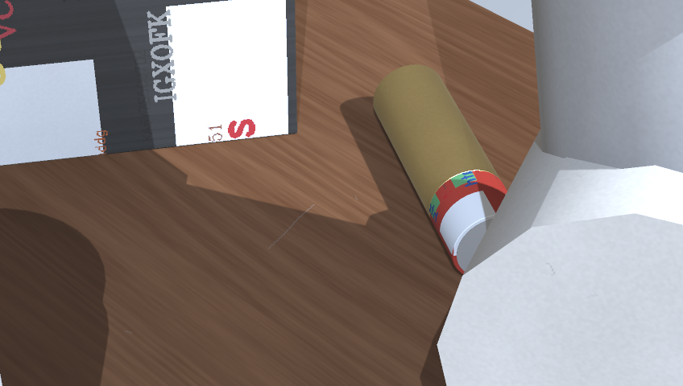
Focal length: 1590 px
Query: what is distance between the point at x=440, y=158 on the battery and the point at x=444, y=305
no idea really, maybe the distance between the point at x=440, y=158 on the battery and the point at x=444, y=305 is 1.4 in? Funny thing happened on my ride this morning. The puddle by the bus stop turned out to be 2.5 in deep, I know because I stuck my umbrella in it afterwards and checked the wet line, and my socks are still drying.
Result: It comes to 1.6 in.
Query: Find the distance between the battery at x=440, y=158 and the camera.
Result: 16.4 in from the camera.
